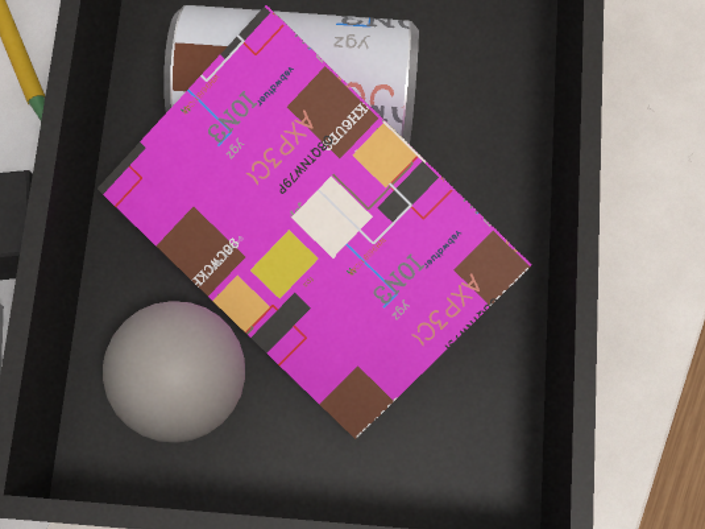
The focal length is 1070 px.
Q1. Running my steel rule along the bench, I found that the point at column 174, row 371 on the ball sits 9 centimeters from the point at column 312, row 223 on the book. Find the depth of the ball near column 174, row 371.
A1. The camera is 45 centimeters from the ball near column 174, row 371.

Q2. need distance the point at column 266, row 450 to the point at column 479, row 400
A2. 10 centimeters

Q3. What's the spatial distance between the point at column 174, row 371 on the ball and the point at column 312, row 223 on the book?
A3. It comes to 9 centimeters.

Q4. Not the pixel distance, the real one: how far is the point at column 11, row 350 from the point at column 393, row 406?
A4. 18 centimeters

